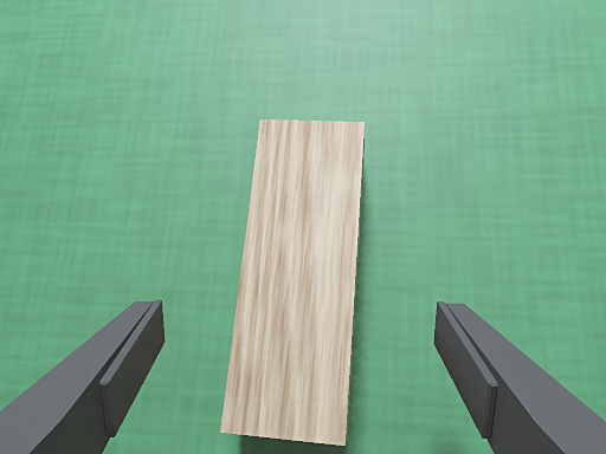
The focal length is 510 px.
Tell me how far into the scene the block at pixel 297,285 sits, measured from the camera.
15.1 cm
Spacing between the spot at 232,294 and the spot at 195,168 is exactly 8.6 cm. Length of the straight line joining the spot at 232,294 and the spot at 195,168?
8.6 cm
